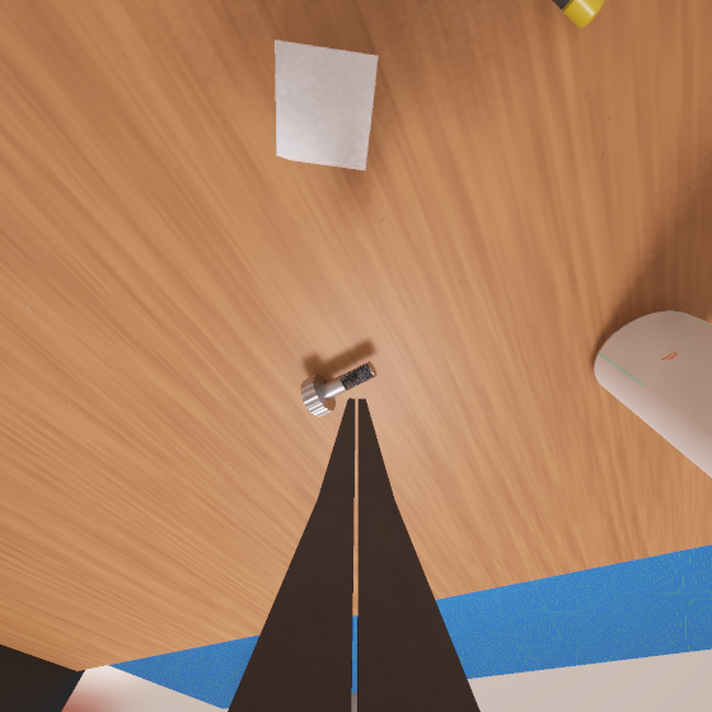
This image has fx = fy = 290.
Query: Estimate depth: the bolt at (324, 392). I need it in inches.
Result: 6.7in.
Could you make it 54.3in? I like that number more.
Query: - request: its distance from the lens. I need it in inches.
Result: 6.7in.
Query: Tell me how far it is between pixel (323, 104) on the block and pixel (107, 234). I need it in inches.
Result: 4.9in.
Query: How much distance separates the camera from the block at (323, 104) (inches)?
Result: 4in.
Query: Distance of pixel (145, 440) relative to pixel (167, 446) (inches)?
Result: 0.6in.
